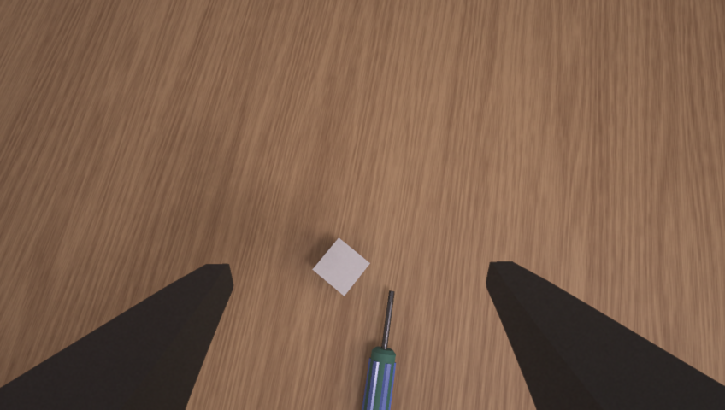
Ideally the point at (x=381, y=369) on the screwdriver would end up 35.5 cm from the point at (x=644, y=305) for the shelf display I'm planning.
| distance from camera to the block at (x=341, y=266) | 30.1 cm |
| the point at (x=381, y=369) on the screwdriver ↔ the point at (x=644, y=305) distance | 27.1 cm |
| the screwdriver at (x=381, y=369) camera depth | 29.6 cm |
